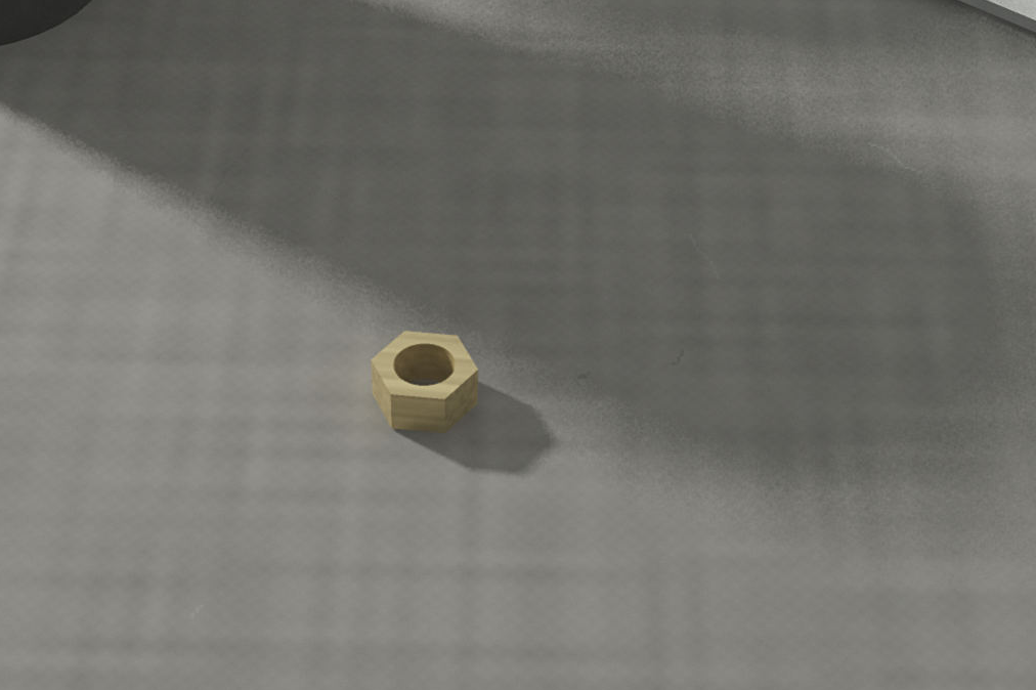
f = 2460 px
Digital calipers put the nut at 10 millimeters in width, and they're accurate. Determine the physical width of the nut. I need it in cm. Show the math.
Real size = 1.0 cm (your figure)
Answer: 1.0 cm
